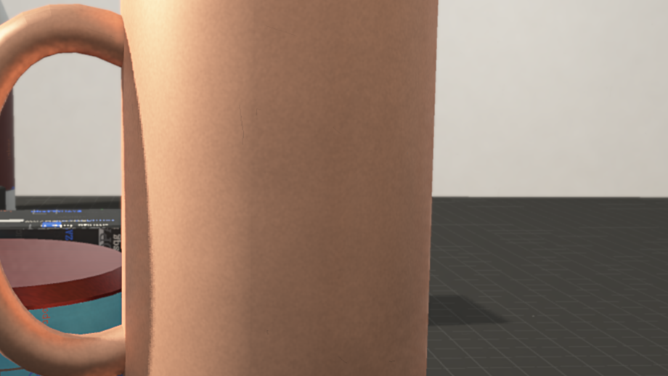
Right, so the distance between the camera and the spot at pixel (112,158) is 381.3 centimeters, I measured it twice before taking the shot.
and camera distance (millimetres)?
3813 mm

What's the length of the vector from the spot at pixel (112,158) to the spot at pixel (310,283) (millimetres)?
~3668 mm

